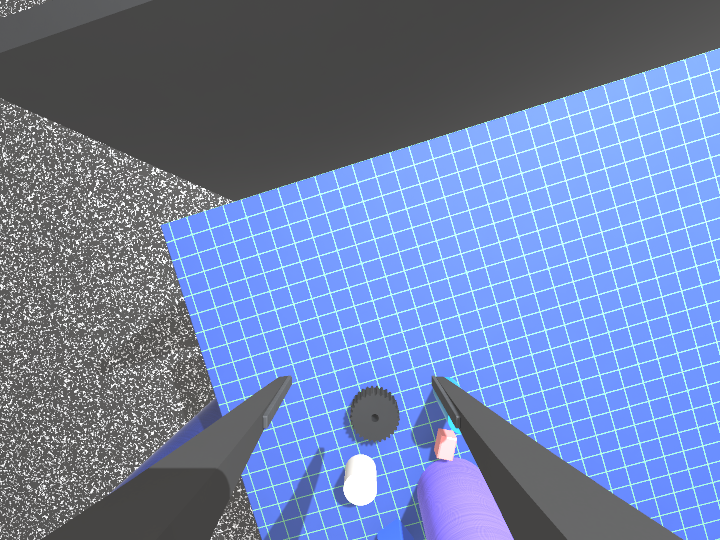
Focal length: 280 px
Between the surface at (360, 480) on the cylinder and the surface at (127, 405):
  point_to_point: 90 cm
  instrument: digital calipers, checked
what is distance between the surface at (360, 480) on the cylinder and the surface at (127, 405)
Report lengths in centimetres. 90 cm
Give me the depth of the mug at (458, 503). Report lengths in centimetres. 20.4 cm
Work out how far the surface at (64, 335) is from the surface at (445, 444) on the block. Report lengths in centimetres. 107.1 cm
